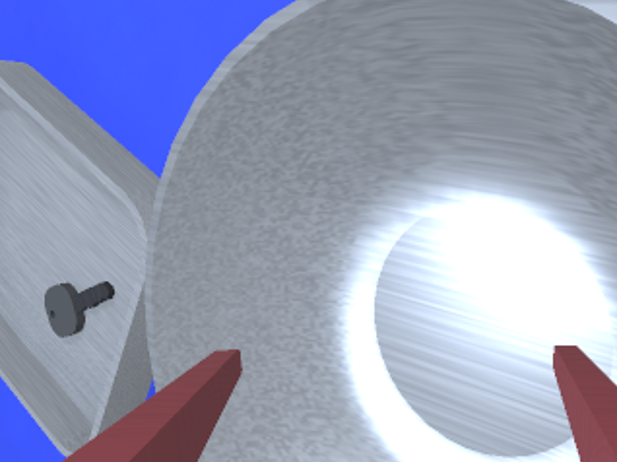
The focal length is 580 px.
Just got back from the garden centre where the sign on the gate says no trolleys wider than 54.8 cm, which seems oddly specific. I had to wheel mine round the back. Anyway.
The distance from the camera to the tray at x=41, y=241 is 29.6 cm.
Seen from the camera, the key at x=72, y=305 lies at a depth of 27.9 cm.
